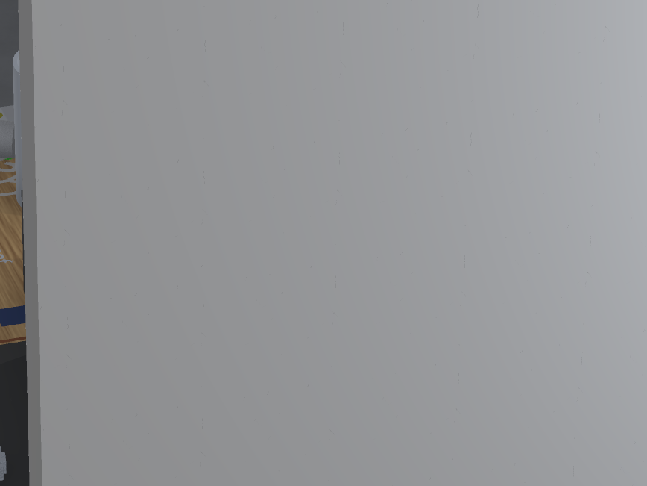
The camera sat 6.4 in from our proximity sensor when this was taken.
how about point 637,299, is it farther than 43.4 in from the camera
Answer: yes
